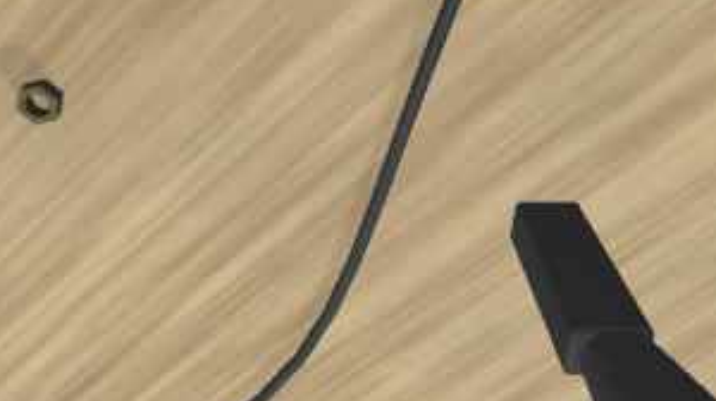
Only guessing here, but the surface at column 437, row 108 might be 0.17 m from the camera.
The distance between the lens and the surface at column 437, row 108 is 0.179 m.
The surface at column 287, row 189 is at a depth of 0.189 m.
